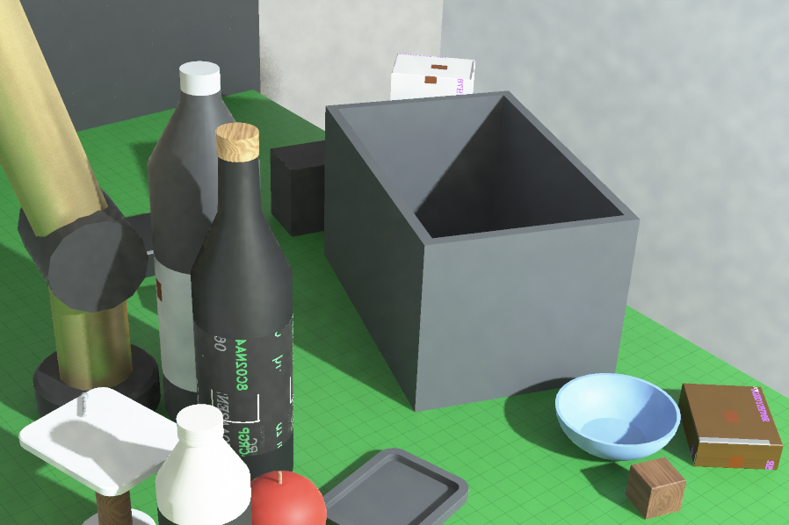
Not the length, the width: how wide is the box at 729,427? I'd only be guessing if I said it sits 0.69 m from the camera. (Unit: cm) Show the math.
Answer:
Depth ≈ 111.6 cm
Edges: (683, 424), (776, 428)
Span in pixels = √((776 − 683)² + (428 − 424)²) = 93 px
Focal length ≈ 1270 px
Actual span = depth × span in pixels / focal length = 111.6 × 93 / 1270 = 8.2 cm
